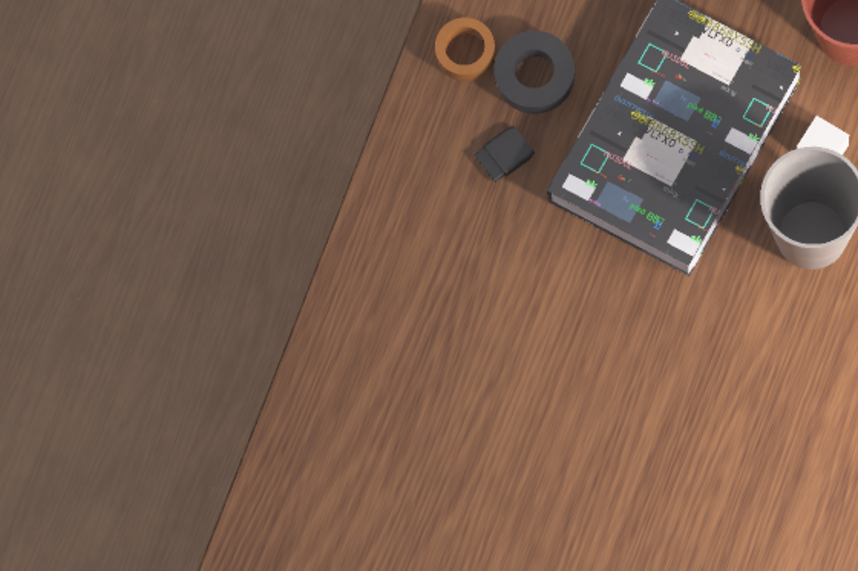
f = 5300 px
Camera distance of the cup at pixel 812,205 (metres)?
4.18 meters.
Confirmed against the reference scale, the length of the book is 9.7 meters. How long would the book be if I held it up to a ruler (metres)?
It looks closer to 0.19 meters, so I'd double-check that 9.7 meters.
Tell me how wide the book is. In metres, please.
0.13 meters.
